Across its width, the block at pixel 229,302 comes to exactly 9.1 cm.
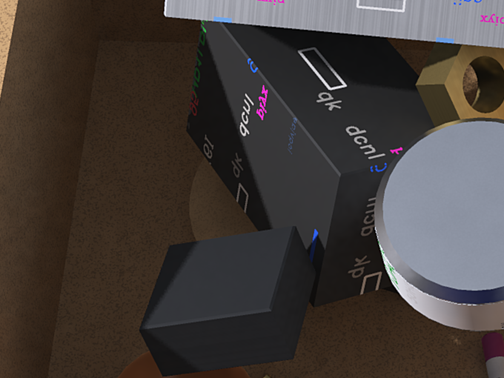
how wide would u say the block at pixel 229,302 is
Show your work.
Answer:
Actual span: about 9.1 cm (as stated)
So the width is 9.1 cm.
